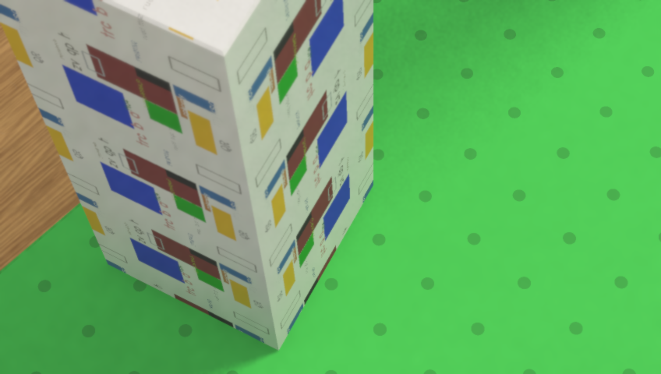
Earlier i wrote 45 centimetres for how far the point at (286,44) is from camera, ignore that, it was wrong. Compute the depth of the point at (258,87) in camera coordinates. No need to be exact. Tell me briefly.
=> Approximately 36 centimetres.
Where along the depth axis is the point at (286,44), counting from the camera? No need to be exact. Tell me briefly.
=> Approximately 37 centimetres.
